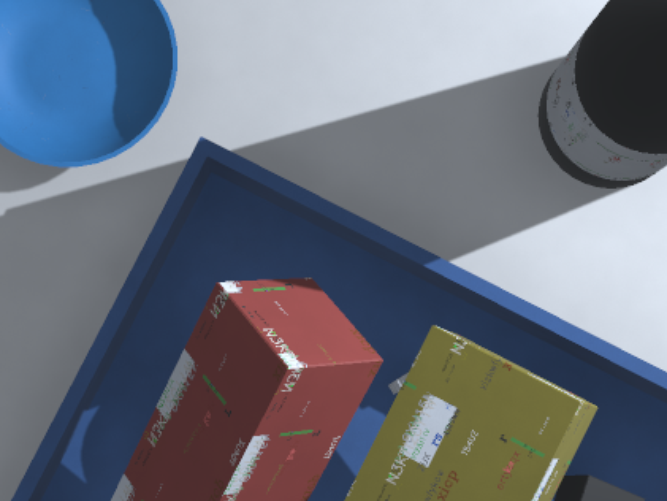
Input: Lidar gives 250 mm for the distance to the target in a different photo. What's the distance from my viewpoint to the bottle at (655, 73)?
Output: 1011 mm.
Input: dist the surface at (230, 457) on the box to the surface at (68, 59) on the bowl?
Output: I get 302 mm.
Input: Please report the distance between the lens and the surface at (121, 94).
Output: About 1263 mm from the camera.
